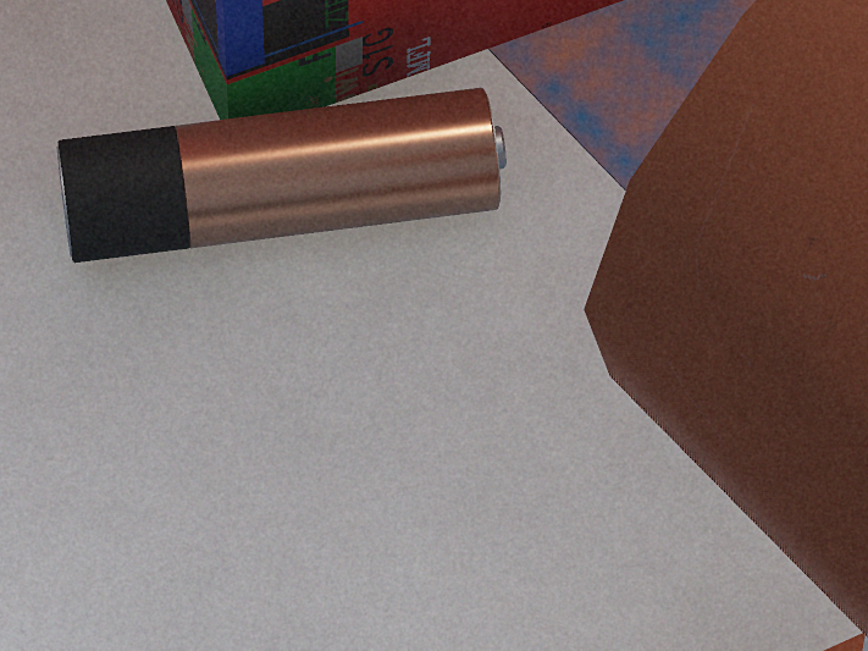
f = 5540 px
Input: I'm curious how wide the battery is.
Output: Around 14 millimetres
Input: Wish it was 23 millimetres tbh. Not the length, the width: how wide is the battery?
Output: Around 14 millimetres
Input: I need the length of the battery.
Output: Around 51 millimetres
